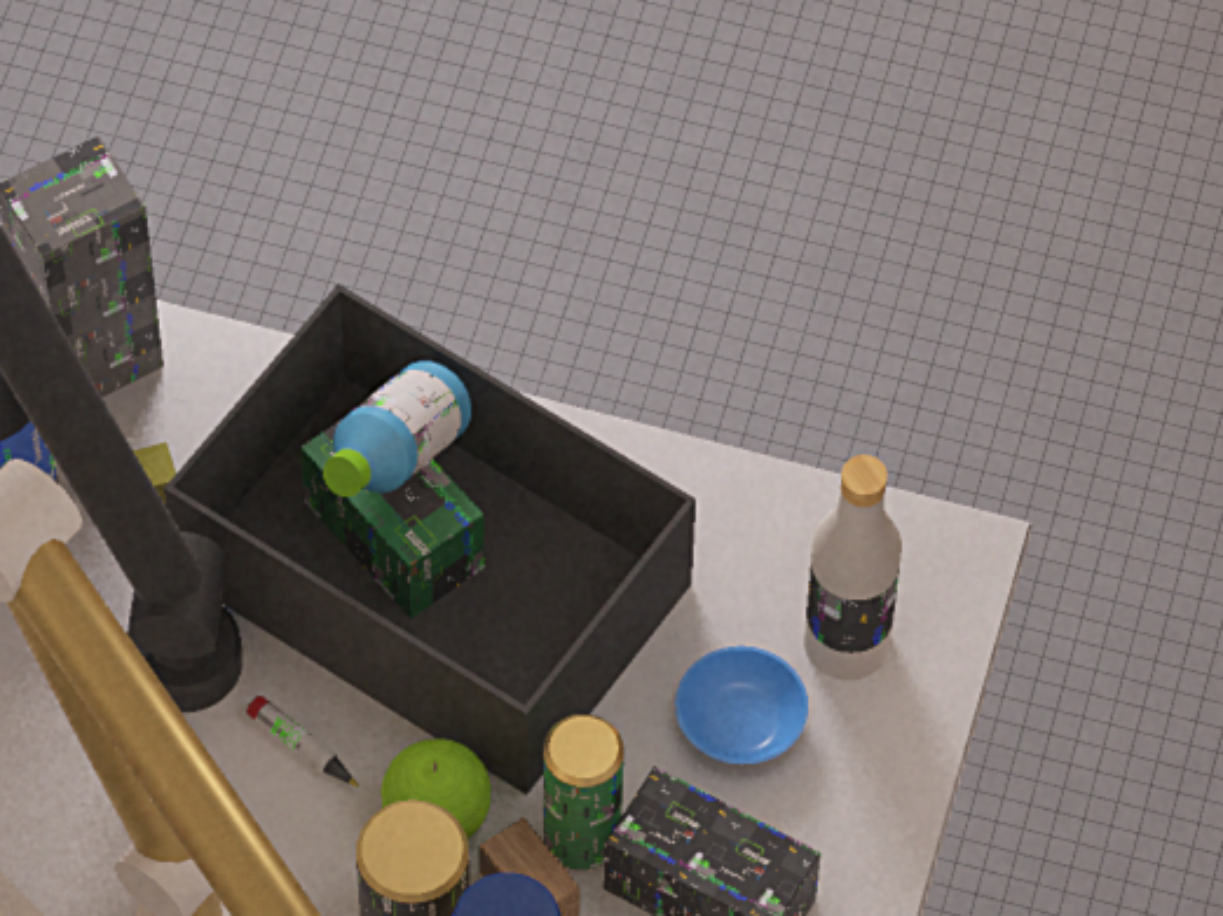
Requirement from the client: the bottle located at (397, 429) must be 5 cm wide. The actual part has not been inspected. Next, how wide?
About 6 cm.
